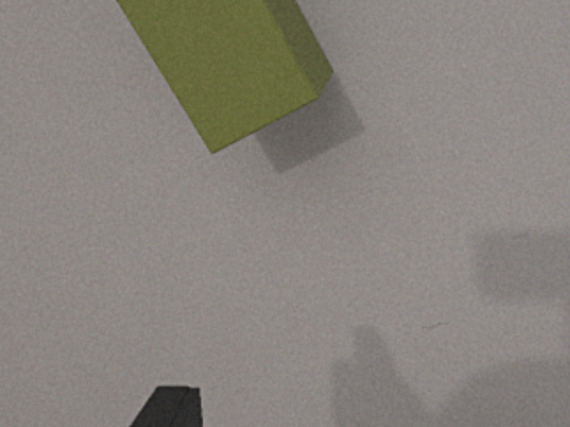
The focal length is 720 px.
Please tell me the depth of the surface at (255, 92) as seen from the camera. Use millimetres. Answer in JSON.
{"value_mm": 213}
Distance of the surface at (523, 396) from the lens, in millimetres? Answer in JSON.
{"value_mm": 297}
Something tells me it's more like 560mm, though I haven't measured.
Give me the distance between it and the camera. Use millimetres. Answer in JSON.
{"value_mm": 297}
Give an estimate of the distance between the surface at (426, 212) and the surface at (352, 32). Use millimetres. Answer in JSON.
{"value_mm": 74}
